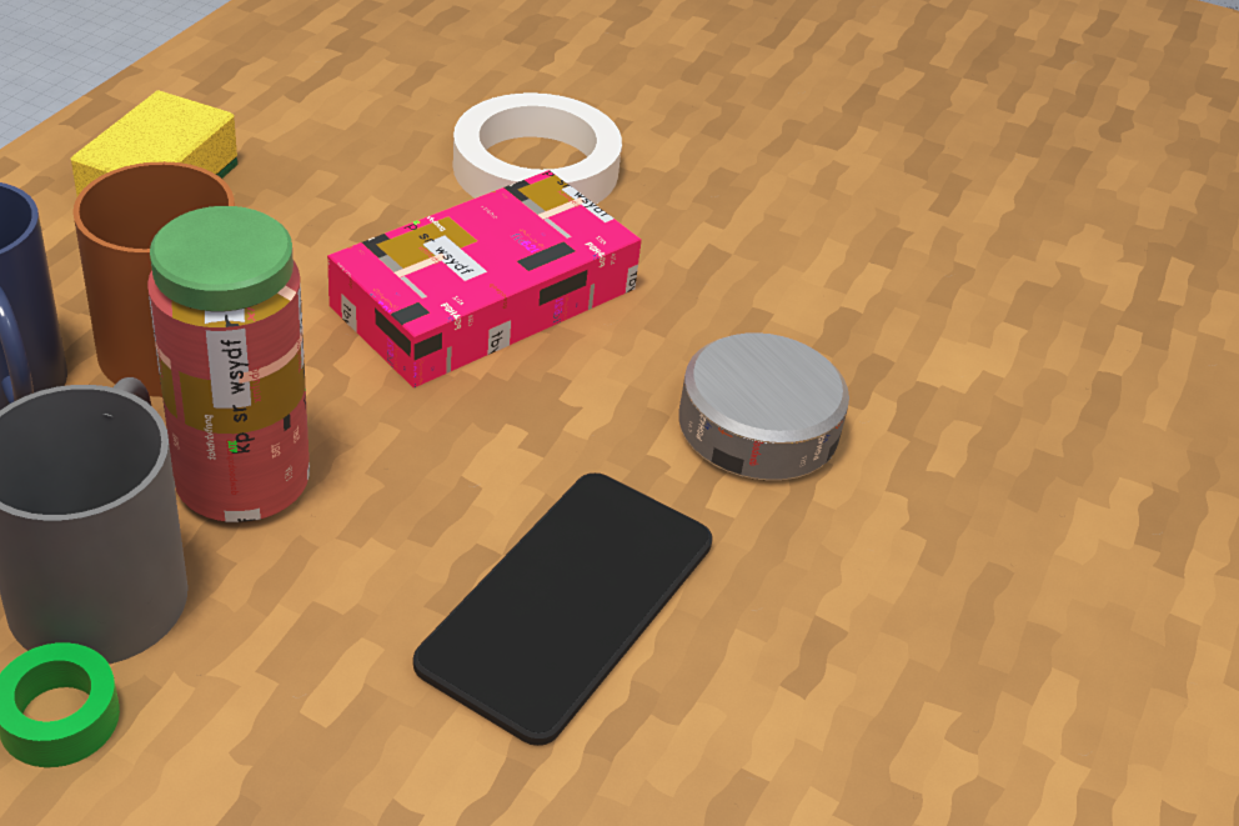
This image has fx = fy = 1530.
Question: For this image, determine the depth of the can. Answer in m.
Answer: 0.775 m

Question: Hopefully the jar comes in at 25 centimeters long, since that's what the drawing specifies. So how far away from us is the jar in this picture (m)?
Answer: 0.675 m

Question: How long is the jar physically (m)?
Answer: 0.155 m

